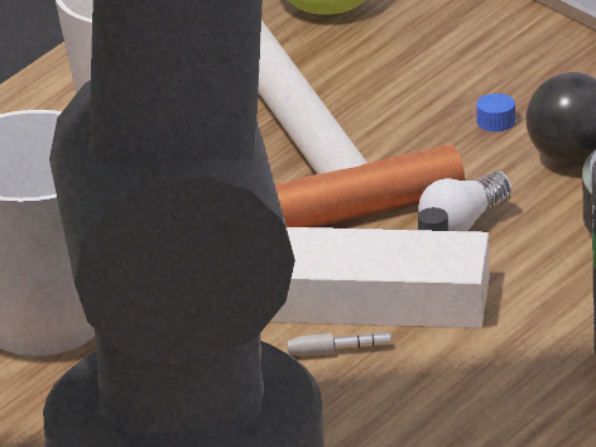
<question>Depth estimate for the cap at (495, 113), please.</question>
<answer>9.7 feet</answer>
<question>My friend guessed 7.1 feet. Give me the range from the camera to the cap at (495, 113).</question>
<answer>9.7 feet</answer>
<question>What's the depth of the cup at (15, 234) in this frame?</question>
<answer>9 feet</answer>
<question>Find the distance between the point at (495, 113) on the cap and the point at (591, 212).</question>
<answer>0.4 feet</answer>
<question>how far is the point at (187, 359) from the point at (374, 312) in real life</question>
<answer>0.7 feet</answer>
